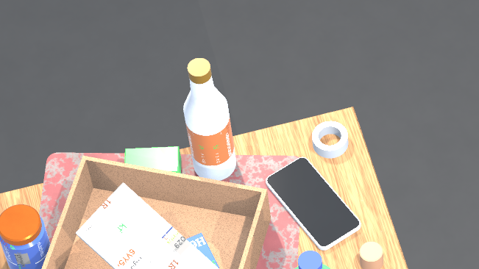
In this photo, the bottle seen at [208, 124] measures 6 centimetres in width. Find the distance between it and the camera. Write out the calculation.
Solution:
Physical size = 6.0 cm, as given
Edge pixels: (185, 122), (229, 116)
Apparent size = √((229 - 185)² + (122 - 116)²) = 44 px
Focal length ≈ 1990 px
Distance from the camera = focal length × physical size / apparent size = 1990 × 6.0 / 44 = 271.4 cm
